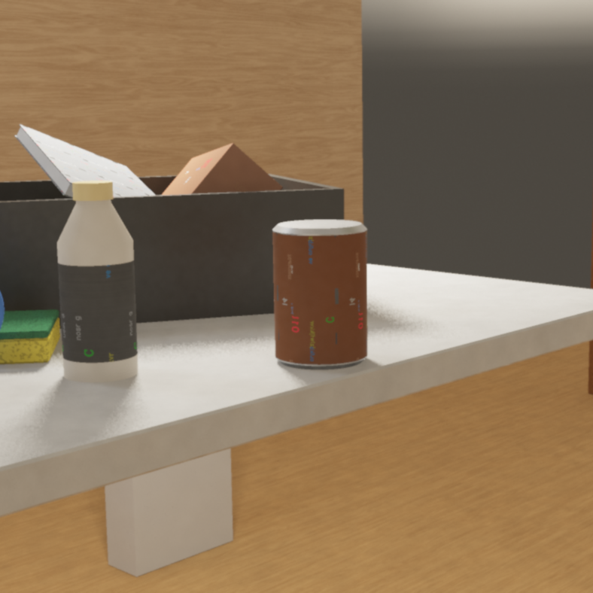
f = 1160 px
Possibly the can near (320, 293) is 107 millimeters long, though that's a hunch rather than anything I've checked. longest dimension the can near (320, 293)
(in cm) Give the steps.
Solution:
Depth ~ 89.5 cm
Opposite edges: (319, 220), (319, 369)
Size in pixels = 369 - 220 = 149 px
Real size = depth * size in pixels / focal length = 89.5 * 149 / 1160 = 11.5 cm
